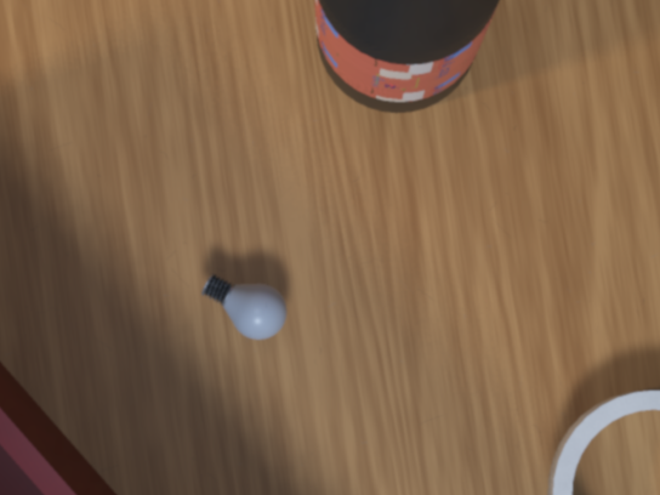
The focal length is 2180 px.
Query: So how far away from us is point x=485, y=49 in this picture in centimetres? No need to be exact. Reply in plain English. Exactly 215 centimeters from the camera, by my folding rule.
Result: That's 215 centimeters.
